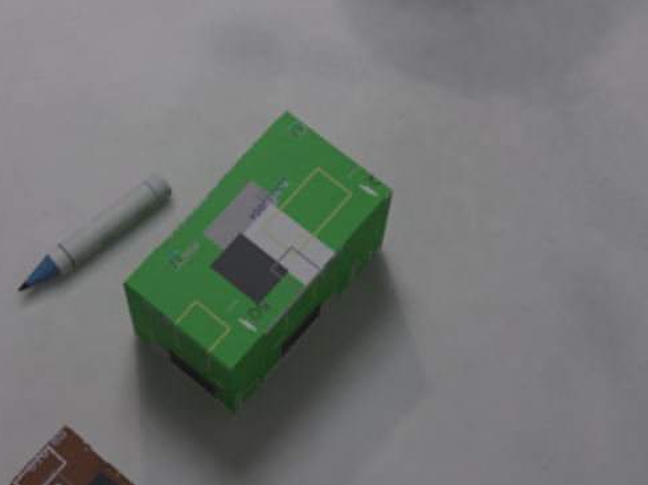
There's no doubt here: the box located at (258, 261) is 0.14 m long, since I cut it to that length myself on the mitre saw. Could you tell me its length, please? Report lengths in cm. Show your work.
Real size = 14.0 cm (as stated)
Answer: 14.0 cm
